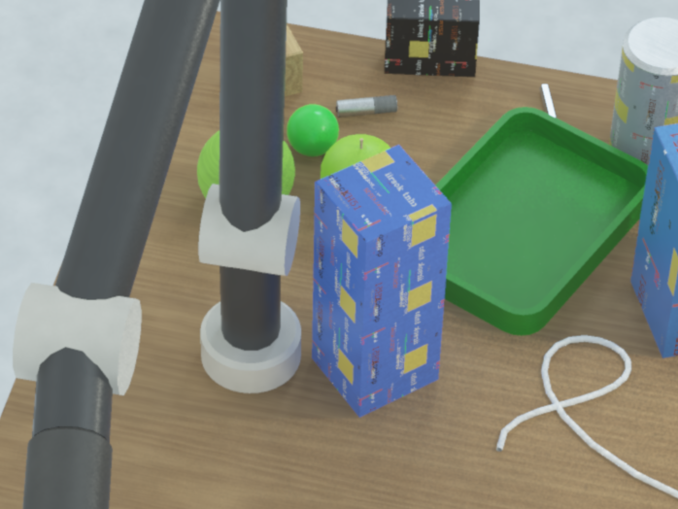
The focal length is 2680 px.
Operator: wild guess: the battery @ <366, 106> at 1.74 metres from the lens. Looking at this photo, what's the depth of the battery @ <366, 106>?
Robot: 2.24 metres
